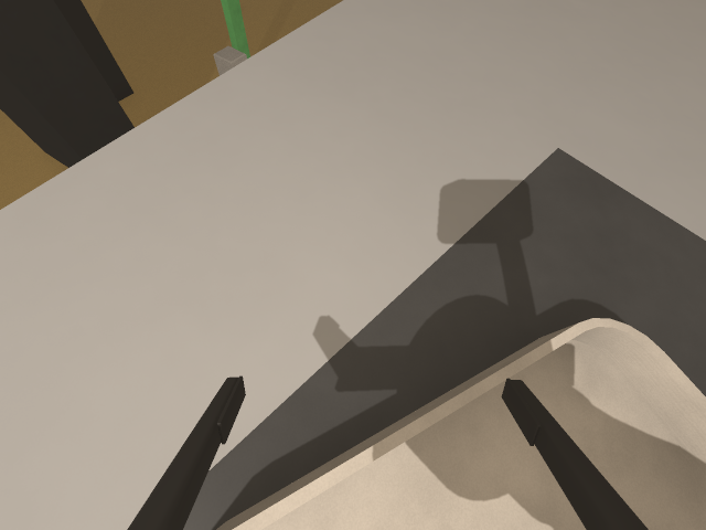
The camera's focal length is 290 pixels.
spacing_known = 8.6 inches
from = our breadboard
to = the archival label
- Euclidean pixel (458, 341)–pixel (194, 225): 7.2 inches.
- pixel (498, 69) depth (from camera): 12.7 inches.
